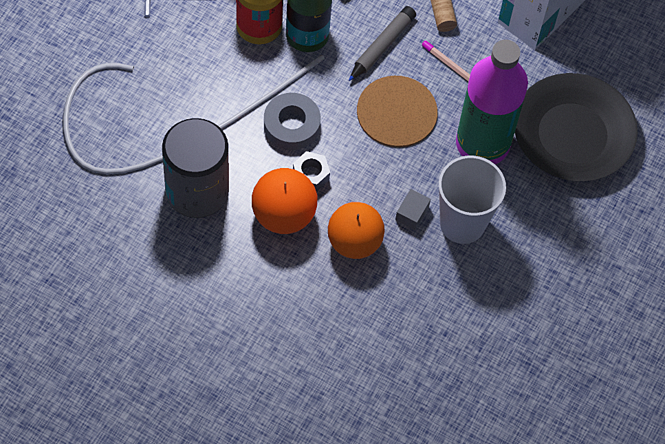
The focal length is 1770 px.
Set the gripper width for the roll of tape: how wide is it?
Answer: 0.07m
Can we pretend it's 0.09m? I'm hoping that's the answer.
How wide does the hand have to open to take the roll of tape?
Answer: 0.07m
